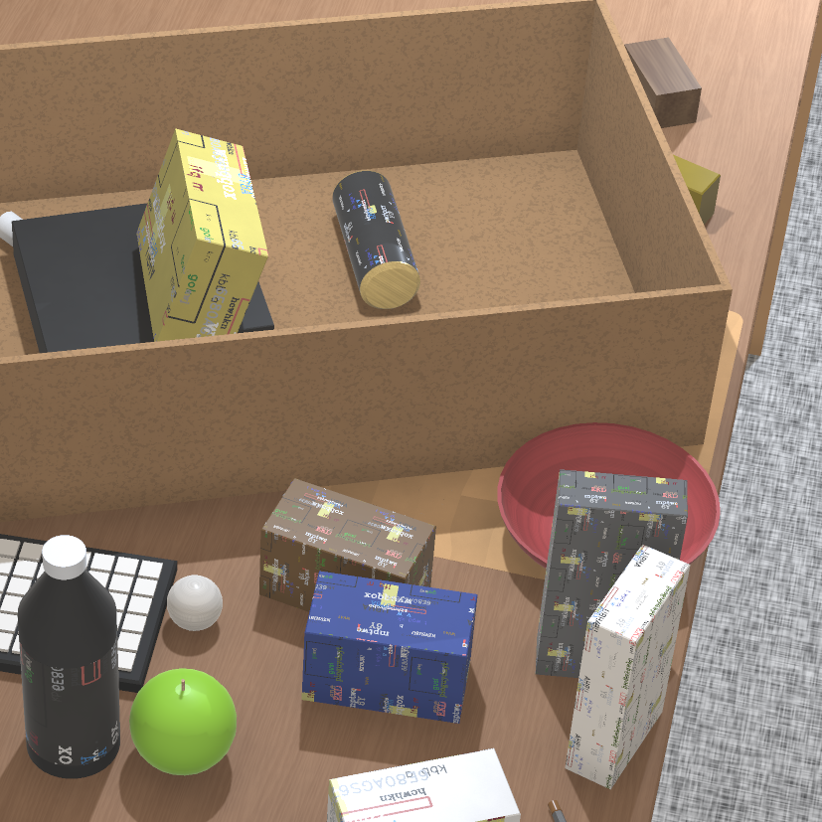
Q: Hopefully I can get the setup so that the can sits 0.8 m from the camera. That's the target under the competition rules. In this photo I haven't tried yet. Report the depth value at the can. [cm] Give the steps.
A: Physical size ≈ 5.2 cm
Endpoints: (347, 248), (403, 230)
Size in the image = √((403 - 347)² + (248 - 230)²) = 59 px
Focal length ≈ 2720 px
Distance = focal length · physical size / size in the image = 2720 · 5.2 / 59 = 239.7 cm
